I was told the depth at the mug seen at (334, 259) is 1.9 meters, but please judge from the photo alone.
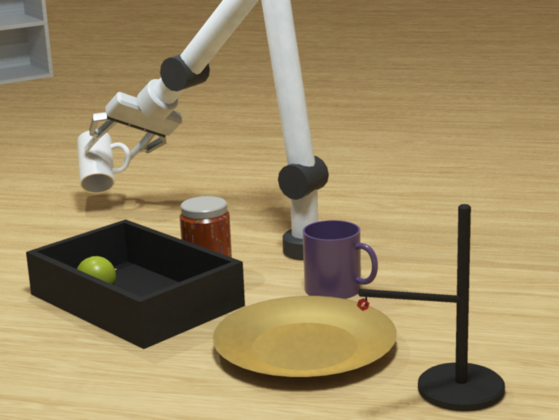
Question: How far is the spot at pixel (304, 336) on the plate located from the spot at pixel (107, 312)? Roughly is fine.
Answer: 0.3 meters.

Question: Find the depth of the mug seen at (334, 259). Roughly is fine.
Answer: 1.7 meters.

